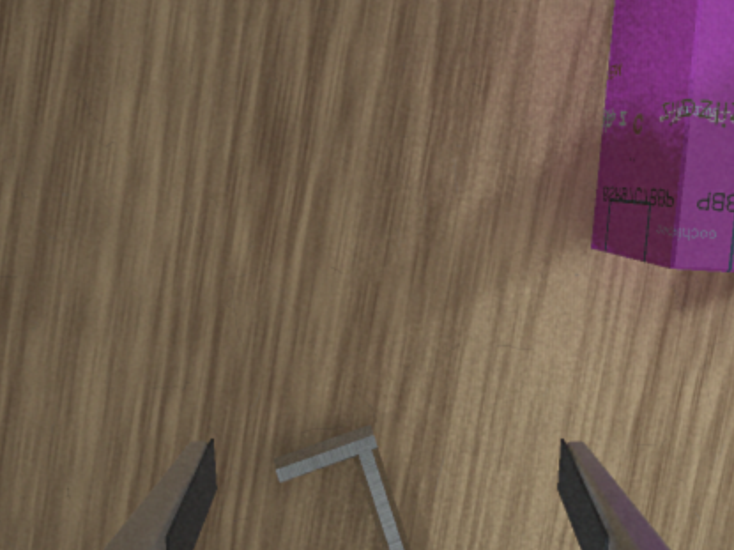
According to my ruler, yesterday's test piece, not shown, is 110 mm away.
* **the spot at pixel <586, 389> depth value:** 210 mm.
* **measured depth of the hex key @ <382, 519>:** 202 mm.
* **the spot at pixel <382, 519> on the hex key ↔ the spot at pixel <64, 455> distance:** 93 mm.
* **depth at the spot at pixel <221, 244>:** 191 mm.
